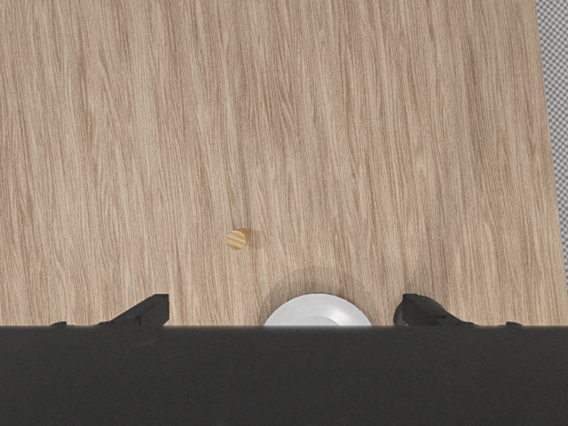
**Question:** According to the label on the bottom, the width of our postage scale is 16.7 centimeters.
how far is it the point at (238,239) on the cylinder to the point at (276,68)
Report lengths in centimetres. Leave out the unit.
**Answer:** 30.8

